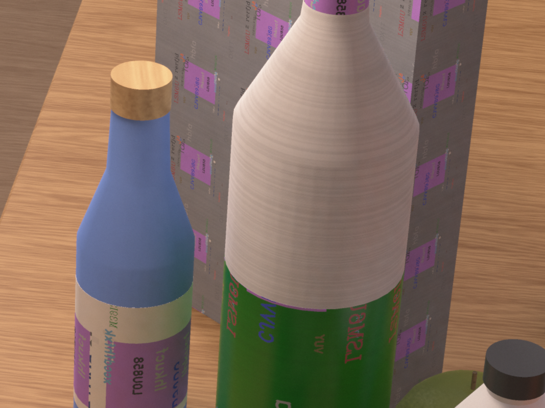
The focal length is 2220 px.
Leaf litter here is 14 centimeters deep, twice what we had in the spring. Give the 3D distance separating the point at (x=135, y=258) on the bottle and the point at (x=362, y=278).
12.3 centimeters.
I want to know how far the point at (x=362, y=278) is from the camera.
104.4 centimeters.
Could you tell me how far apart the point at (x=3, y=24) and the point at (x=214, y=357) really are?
208.1 centimeters.
